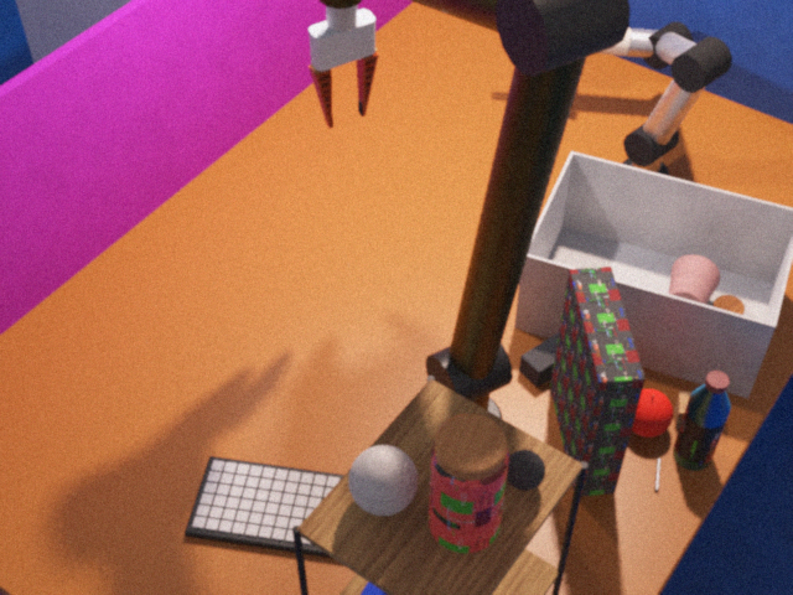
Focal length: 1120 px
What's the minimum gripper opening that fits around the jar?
6.7 centimeters
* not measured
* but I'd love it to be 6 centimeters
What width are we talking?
6.7 centimeters
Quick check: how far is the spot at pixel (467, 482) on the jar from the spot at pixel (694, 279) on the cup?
93.9 centimeters
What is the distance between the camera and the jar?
97.1 centimeters
